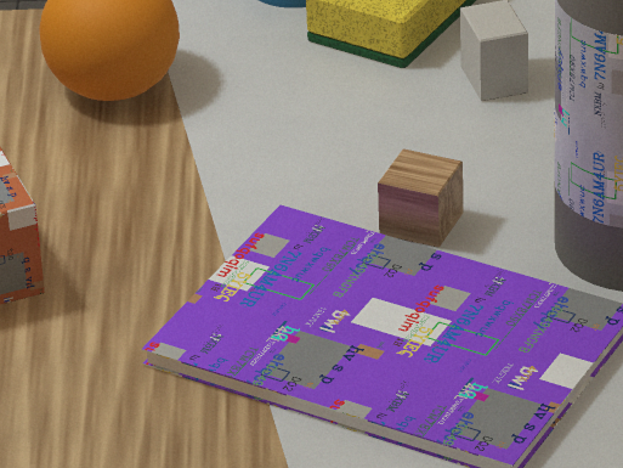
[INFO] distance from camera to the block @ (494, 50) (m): 1.94
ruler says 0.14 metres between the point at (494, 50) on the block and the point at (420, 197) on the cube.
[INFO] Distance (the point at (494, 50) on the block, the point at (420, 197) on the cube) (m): 0.14
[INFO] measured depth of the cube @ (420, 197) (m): 1.77
